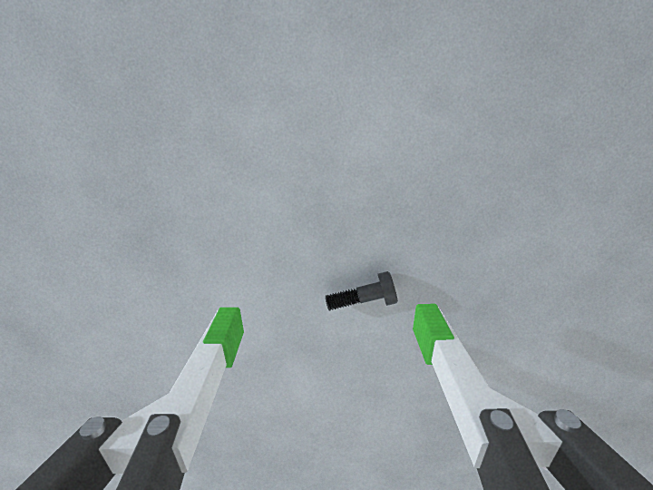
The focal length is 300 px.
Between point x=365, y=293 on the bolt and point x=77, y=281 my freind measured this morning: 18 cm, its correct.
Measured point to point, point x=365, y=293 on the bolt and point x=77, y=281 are 18 cm apart.
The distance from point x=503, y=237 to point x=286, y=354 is 16 cm.
